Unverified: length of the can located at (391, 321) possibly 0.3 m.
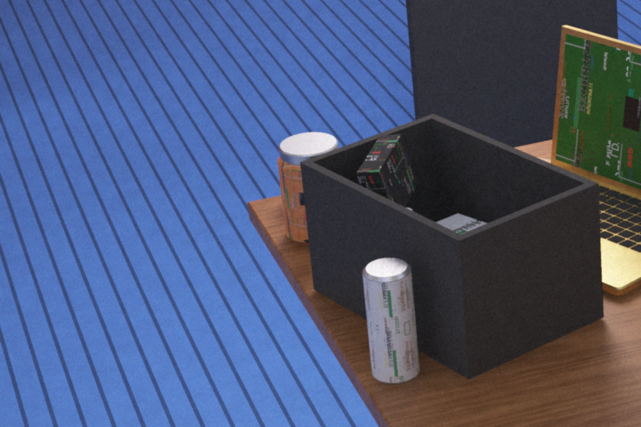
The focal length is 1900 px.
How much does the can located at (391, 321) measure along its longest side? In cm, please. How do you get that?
Depth ≈ 208.0 cm
Edges: (385, 258), (396, 384)
Span in pixels = sqrt((396 - 385)^2 + (384 - 258)^2) = 126 px
True span = depth * span in pixels / focal length = 208.0 * 126 / 1900 = 13.8 cm
